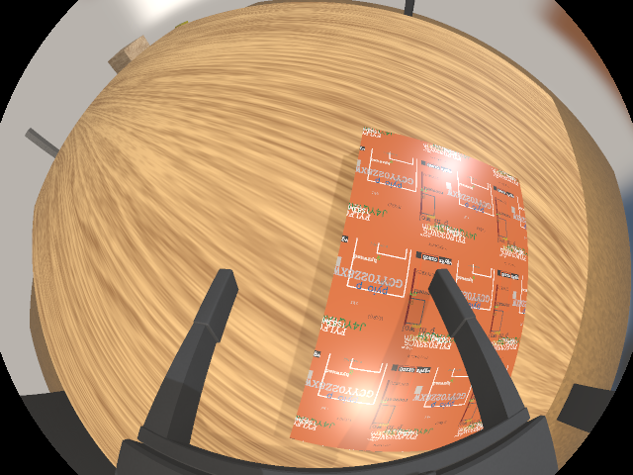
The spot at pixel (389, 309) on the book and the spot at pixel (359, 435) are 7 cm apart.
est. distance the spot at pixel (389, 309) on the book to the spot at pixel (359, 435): 7 cm
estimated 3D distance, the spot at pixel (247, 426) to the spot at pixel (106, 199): 26 cm
